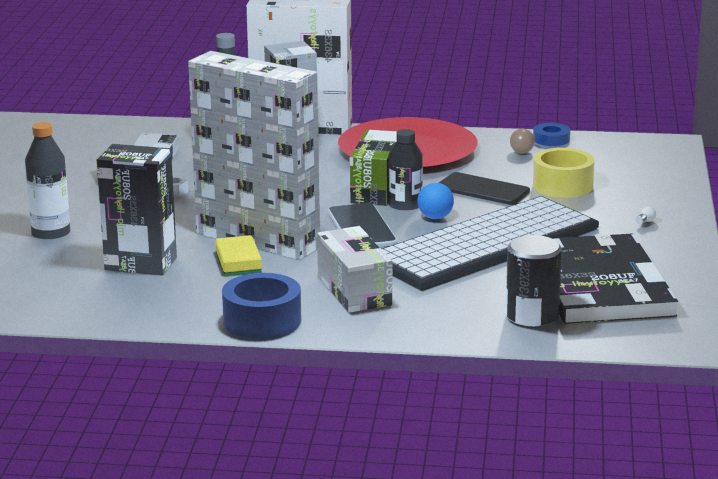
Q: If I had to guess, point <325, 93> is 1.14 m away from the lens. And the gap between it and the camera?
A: about 3.15 m
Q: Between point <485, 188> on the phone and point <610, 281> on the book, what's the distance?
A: about 0.42 m
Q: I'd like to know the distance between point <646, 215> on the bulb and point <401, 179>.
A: about 0.39 m
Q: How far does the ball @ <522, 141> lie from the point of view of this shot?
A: about 3.06 m
